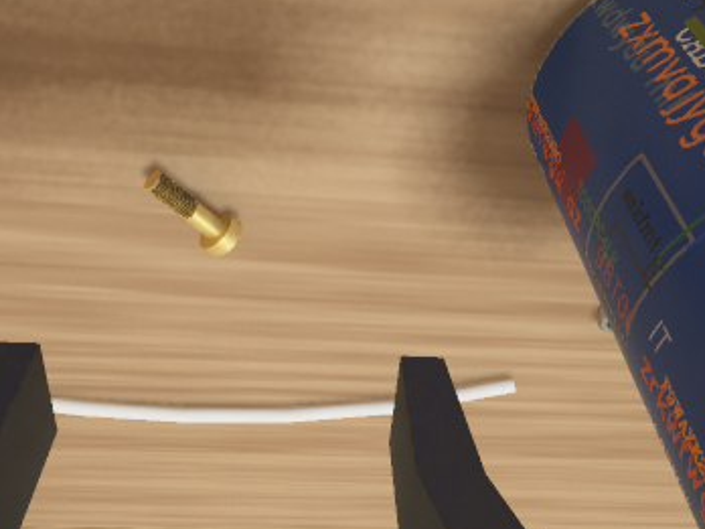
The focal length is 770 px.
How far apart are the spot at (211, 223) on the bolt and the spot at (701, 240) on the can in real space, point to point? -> Approximately 114 mm
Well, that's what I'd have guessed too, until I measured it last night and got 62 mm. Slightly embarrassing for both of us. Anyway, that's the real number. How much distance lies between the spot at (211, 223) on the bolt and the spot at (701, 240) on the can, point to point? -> 62 mm
